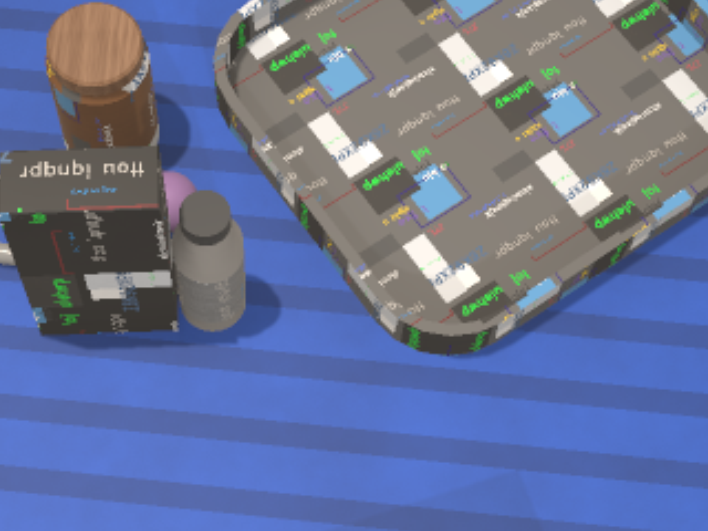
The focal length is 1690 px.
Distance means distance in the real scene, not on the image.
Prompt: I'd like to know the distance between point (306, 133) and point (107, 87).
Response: I'd say 6.6 inches.

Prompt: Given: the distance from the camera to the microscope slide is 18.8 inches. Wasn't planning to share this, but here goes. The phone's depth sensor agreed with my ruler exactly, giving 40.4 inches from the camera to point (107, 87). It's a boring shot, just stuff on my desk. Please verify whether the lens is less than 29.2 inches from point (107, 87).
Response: no

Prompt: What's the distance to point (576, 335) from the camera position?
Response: It's 43.2 inches away.

